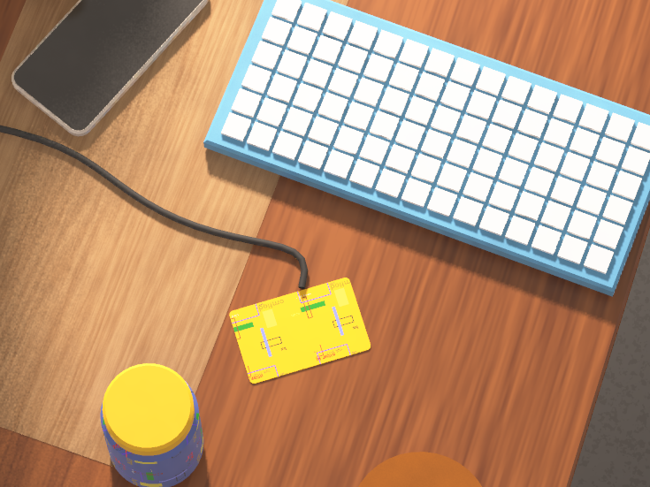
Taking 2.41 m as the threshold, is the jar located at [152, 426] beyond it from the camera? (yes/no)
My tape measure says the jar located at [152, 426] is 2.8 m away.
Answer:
yes
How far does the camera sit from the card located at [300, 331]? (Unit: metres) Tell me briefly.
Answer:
2.95 m.
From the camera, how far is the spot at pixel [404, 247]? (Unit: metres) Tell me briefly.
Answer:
2.97 m from the camera.
